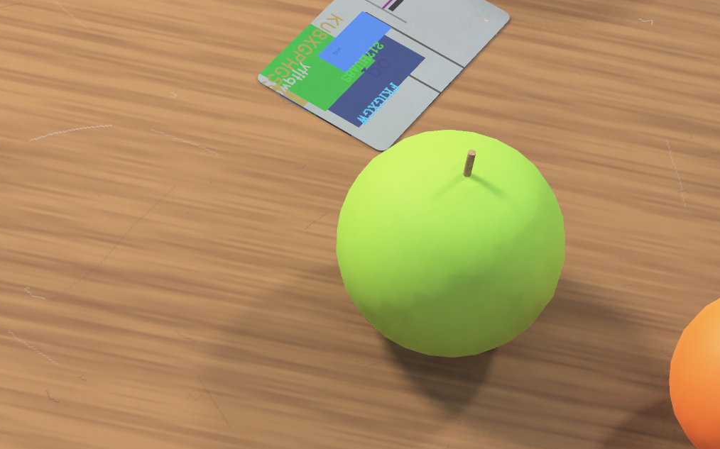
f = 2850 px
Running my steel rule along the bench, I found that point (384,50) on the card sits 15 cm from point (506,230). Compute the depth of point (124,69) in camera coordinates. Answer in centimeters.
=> 99.7
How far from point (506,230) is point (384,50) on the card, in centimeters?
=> 15
